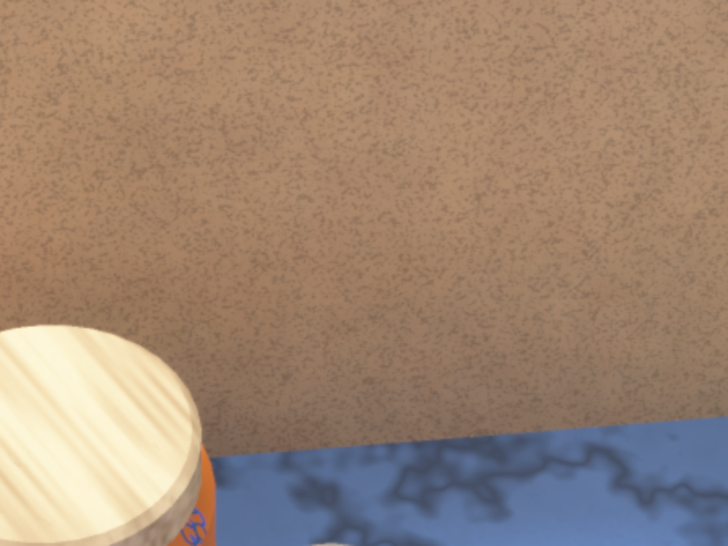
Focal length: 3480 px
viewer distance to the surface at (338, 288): 81 cm
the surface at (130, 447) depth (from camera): 71.4 cm
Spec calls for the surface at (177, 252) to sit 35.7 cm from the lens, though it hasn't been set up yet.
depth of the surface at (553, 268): 81.4 cm
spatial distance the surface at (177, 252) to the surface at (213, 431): 6.3 cm
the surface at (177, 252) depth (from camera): 79.4 cm
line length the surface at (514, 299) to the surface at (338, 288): 4.3 cm
